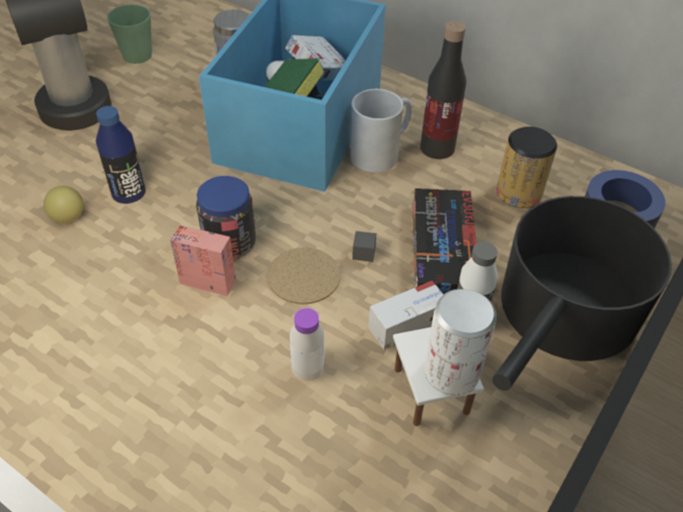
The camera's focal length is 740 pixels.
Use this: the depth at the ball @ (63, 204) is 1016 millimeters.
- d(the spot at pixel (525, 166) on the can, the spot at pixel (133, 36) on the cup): 708 millimeters
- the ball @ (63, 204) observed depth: 1016 millimeters
